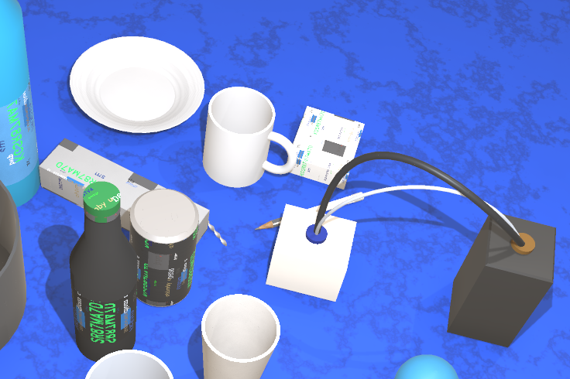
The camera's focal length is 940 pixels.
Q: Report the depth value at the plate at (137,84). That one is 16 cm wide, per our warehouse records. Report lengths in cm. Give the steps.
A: Physical span = 16.0 cm (given)
Edges: (70, 84), (204, 84)
Span in pixels = 204 - 70 = 134 px
Distance = focal length · physical span / span in pixels = 940 · 16.0 / 134 = 112.2 cm
